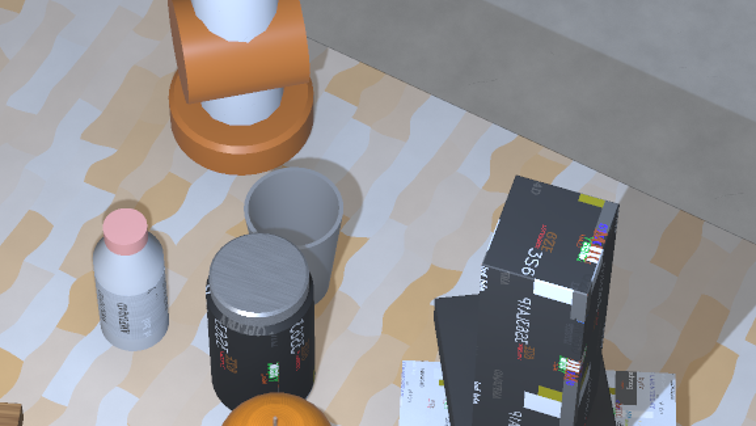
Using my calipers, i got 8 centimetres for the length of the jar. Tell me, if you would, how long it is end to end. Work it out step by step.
Physical size ≈ 8.0 cm (as stated)
No estimate is needed, so the answer is 8.0 cm.
